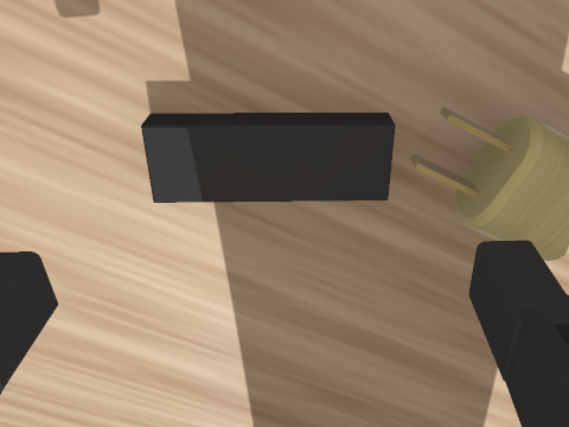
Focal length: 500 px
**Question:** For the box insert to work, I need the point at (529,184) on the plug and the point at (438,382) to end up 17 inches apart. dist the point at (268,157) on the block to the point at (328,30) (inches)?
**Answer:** 1.2 inches

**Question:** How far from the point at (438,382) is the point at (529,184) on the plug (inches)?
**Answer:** 3.5 inches

